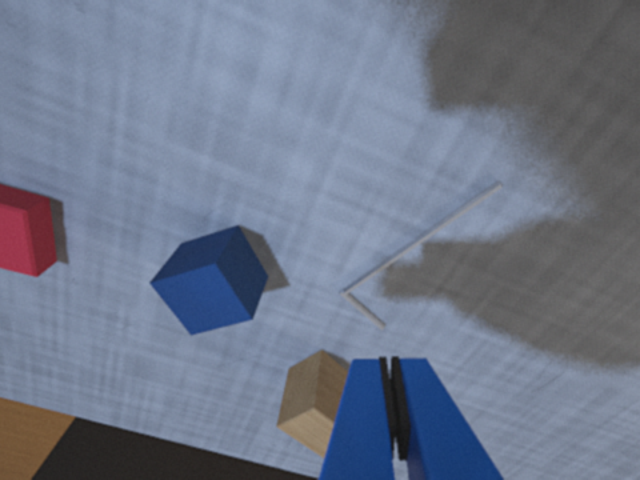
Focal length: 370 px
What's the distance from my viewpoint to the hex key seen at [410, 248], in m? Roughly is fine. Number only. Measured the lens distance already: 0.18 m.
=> 0.18
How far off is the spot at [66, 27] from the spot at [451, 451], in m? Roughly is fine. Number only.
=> 0.19
